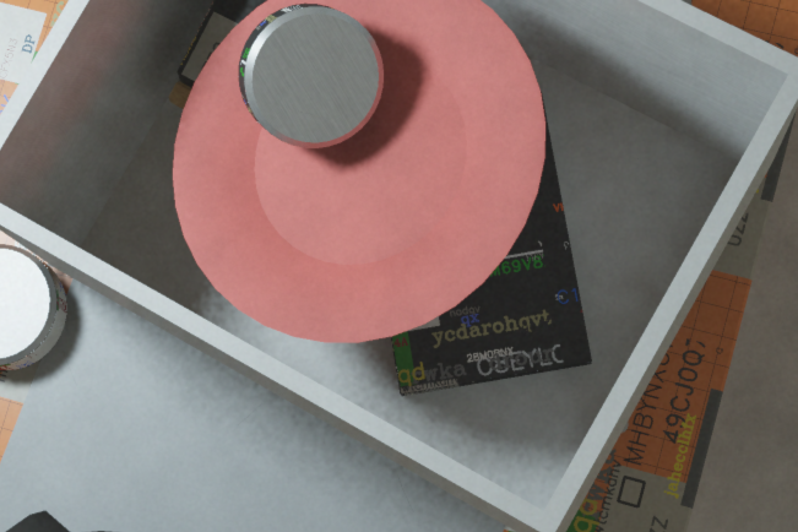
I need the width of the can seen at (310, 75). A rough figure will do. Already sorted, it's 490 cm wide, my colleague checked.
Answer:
That 490 cm doesn't fit this picture. I'd estimate 9 cm.
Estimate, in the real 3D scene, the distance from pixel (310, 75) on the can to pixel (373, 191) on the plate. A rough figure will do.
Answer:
8 cm
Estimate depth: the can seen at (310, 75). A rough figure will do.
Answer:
109 cm
